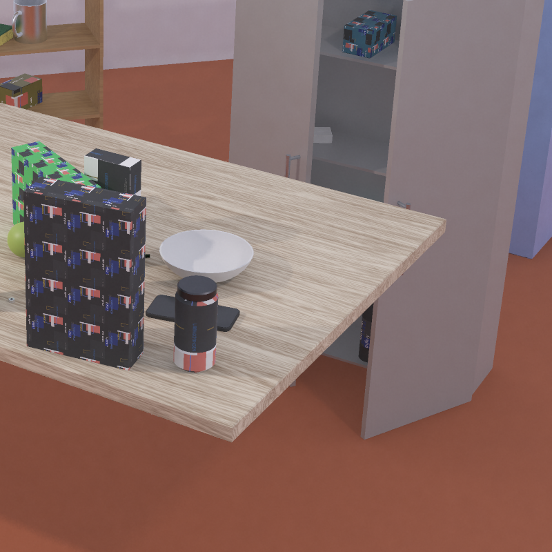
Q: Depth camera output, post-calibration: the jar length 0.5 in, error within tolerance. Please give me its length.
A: I think there's been a mix-up: it looks like 0.5 ft, not 0.5 in.
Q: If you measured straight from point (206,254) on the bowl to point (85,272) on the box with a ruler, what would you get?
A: 1.4 ft.
